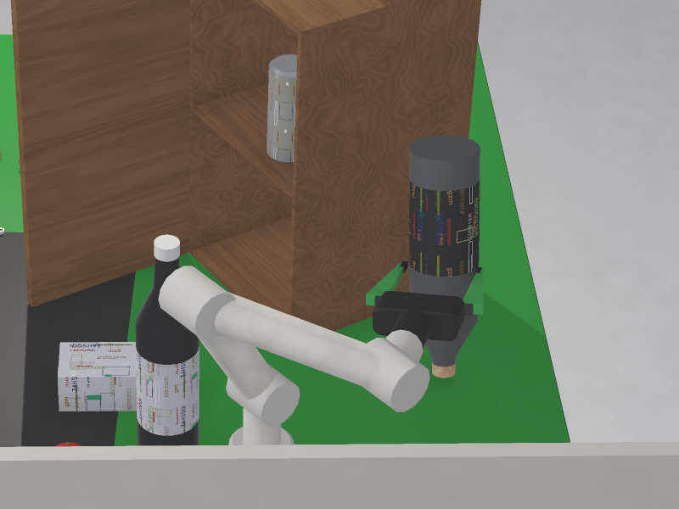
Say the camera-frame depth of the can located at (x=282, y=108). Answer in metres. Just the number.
2.61
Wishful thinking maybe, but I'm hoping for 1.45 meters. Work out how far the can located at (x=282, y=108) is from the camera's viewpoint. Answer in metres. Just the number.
2.61
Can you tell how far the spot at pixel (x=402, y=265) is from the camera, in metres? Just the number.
2.61
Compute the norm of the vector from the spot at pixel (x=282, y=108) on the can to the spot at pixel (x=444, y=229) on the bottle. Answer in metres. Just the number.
0.26
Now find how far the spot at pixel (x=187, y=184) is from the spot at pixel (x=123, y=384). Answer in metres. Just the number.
0.36
